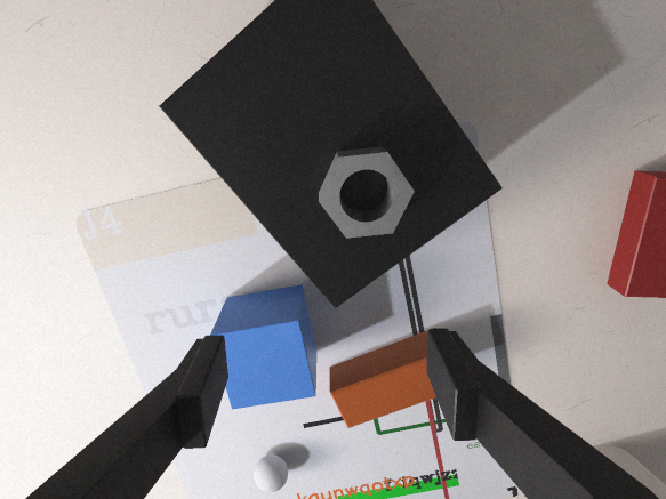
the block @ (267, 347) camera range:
0.289 m
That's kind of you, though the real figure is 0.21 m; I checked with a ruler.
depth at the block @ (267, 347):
0.21 m
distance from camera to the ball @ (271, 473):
0.261 m
